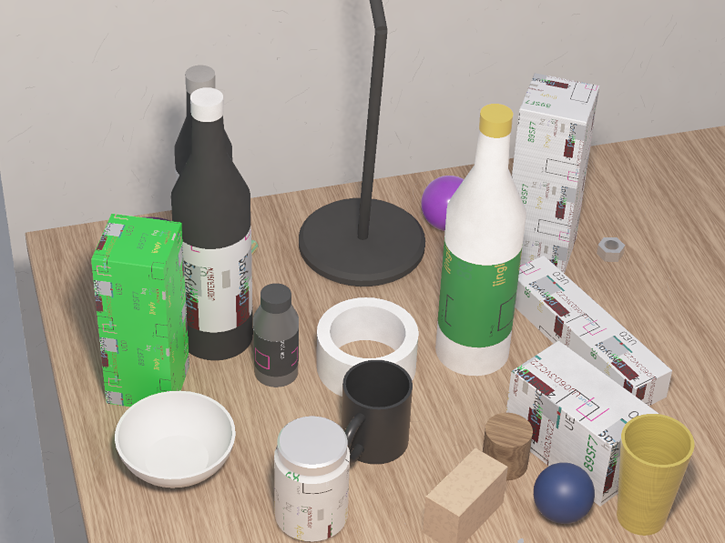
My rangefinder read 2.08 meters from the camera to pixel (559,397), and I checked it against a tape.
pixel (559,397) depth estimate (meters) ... 2.08
